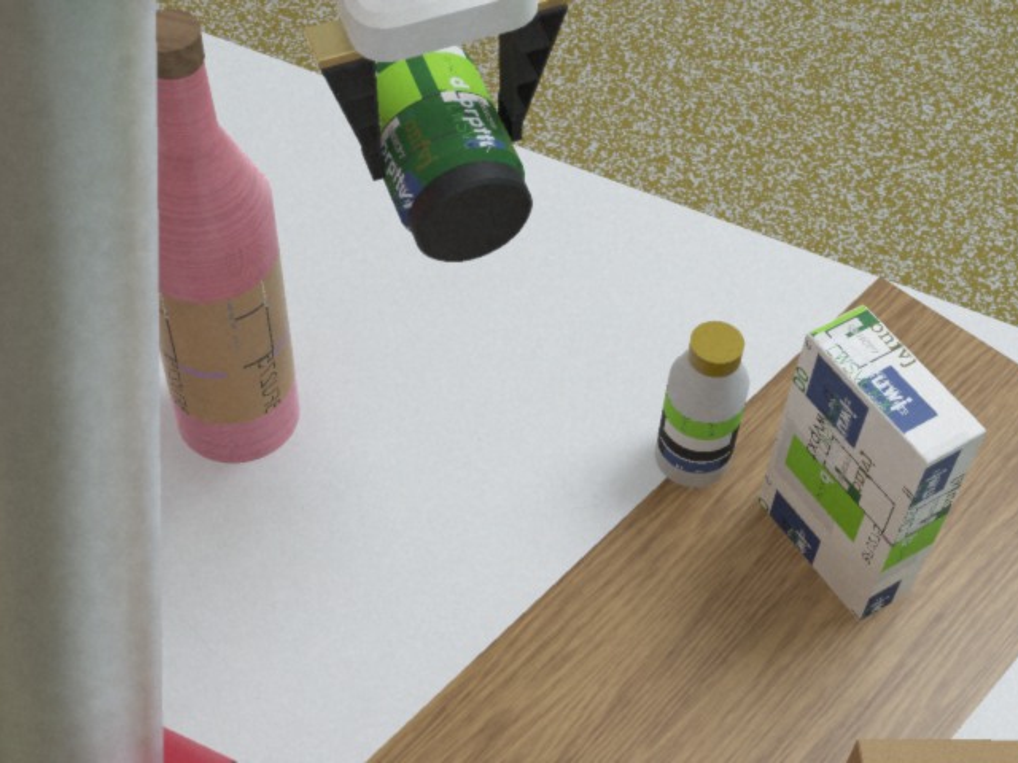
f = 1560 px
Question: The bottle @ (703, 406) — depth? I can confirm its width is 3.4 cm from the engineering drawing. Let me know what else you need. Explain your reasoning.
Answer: Actual size ≈ 3.4 cm (given)
Endpoints: (666, 396), (742, 411)
Size in the image = √((742 − 666)² + (411 − 396)²) = 77 px
Depth = focal length × actual size / size in the image = 1560 × 3.4 / 77 = 68.9 cm
